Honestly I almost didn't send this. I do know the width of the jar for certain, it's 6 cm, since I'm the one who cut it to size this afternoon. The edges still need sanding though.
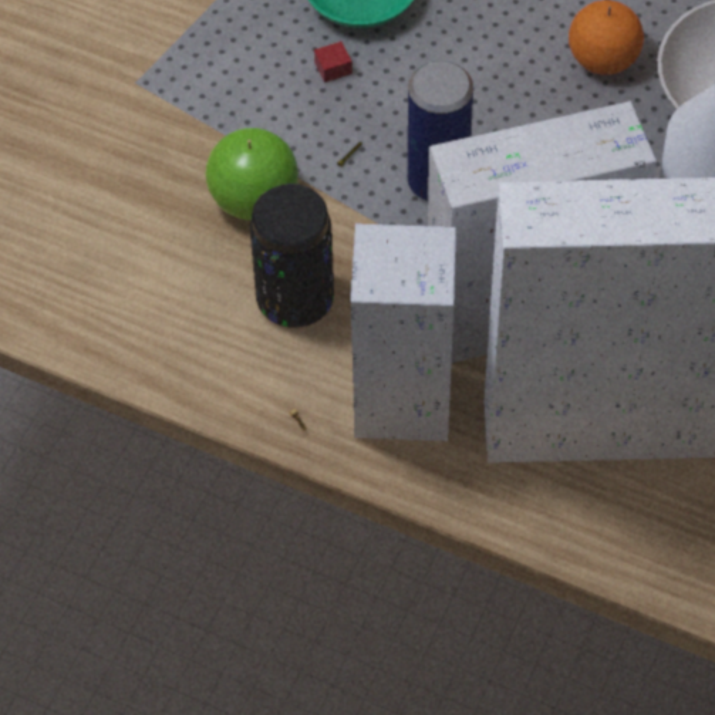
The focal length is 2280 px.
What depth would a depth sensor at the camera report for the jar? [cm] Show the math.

Physical size ≈ 6.0 cm (your figure)
Edges: (252, 257), (332, 254)
Size in pixels = √((332 - 252)² + (257 - 254)²) = 80 px
Depth = focal length · physical size / size in pixels = 2280 · 6.0 / 80 = 171.0 cm
